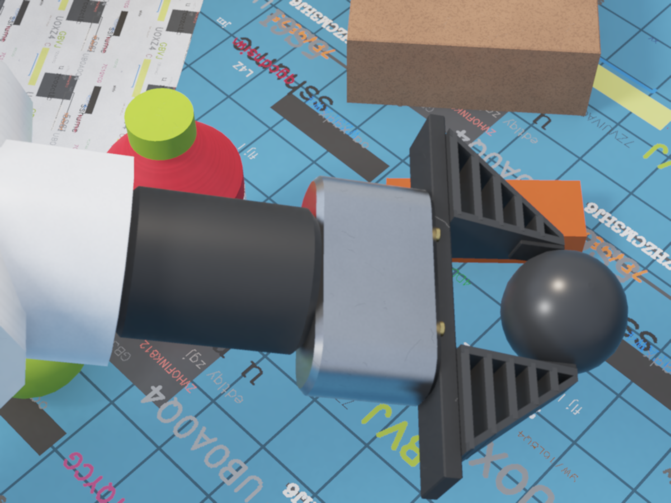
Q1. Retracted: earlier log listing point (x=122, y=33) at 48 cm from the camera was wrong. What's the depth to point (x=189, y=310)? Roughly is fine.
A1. 36 cm

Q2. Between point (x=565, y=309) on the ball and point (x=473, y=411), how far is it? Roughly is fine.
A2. 4 cm

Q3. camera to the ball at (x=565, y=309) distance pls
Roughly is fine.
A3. 39 cm

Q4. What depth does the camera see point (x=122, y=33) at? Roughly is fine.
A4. 74 cm

